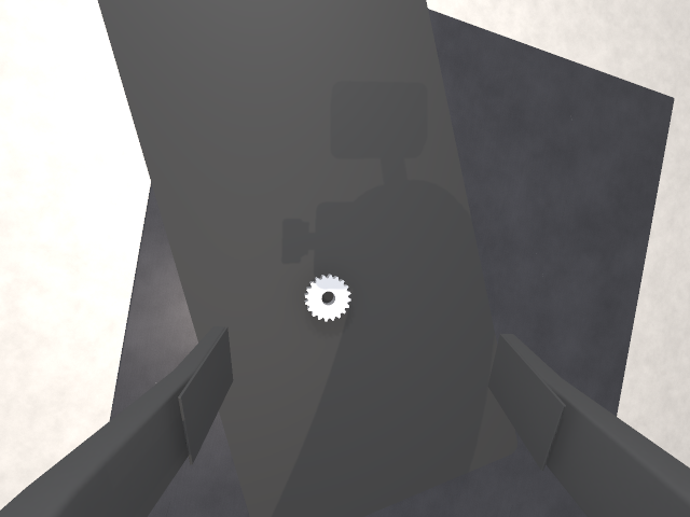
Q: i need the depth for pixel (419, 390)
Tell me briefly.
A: Close to 0.32 m.
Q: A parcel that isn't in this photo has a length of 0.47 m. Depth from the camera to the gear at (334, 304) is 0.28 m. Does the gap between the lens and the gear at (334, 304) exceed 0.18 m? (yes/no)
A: yes
